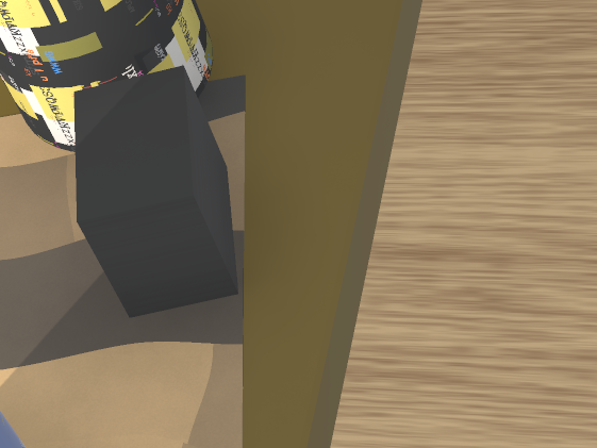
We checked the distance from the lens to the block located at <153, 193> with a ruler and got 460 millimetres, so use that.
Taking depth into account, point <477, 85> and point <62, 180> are 713 millimetres apart.
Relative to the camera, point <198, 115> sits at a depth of 490 millimetres.
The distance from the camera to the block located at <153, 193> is 460 millimetres.
